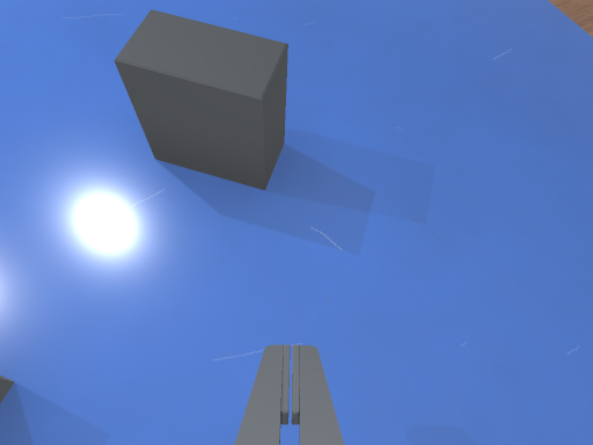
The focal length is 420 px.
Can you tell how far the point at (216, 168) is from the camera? The point at (216, 168) sits about 216mm away.
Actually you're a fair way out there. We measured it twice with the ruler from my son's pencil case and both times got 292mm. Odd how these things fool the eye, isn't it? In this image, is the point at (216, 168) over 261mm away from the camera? yes
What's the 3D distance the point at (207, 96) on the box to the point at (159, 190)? 94mm
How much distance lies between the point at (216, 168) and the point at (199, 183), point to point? I get 18mm.
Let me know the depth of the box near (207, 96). The camera is 229mm from the box near (207, 96).
